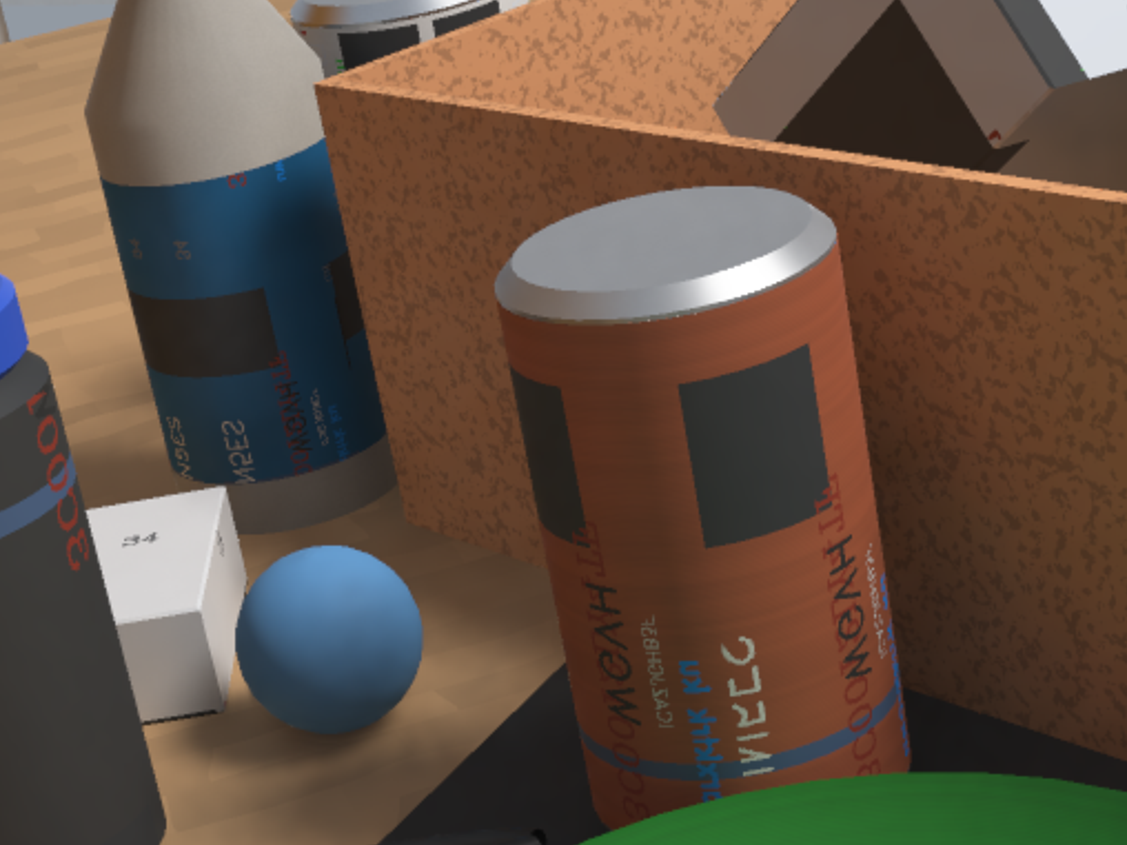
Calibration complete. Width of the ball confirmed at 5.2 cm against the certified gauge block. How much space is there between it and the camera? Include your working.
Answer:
Actual span = 5.2 cm, as given
Endpoints: (236, 639), (420, 639)
Span in the image = 420 - 236 = 184 px
Focal length ≈ 2980 px
Distance from the camera = focal length · actual span / span in the image = 2980 · 5.2 / 184 = 84.2 cm
